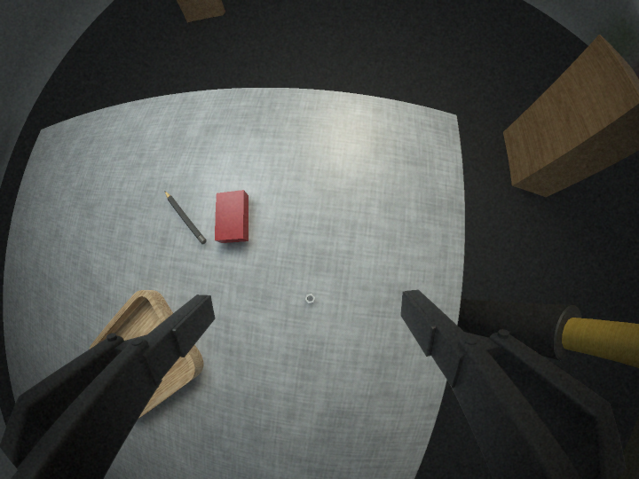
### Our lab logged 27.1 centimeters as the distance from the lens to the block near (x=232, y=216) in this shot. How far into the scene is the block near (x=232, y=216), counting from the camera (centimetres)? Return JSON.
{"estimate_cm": 27.1}

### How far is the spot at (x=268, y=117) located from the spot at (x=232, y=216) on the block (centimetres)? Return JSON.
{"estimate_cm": 15.2}

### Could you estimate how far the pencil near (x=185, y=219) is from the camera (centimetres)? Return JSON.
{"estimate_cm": 28.4}

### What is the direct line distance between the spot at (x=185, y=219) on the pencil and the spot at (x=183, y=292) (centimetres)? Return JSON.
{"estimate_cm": 9.1}

